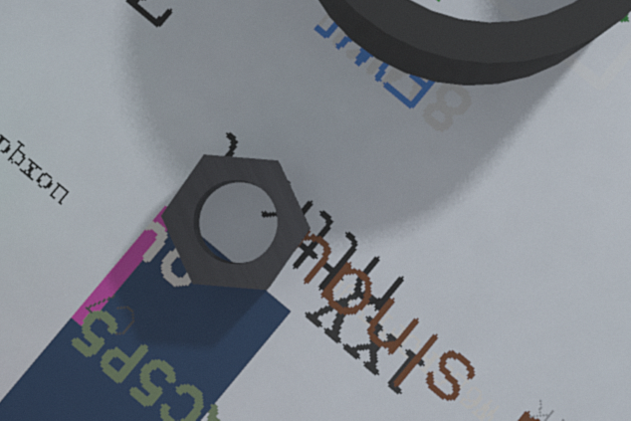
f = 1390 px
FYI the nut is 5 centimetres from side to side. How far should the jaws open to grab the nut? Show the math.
Real size = 5.0 cm, as given
No estimate is needed, so the answer is 5.0 cm.
